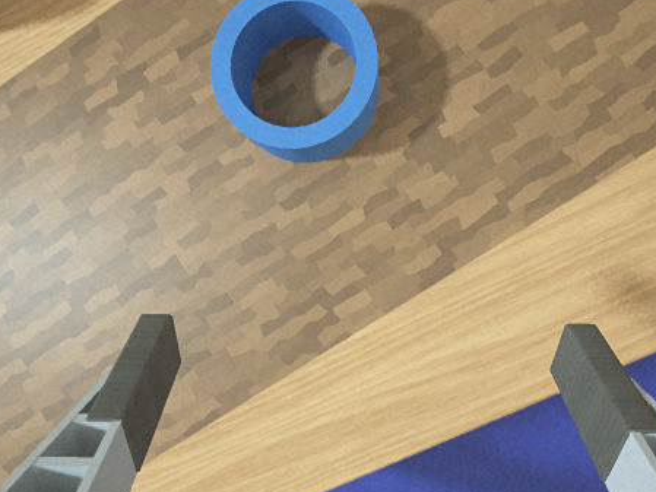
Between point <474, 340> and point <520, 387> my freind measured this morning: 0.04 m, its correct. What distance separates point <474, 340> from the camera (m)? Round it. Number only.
0.31
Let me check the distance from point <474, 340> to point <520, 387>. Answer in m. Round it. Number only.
0.04
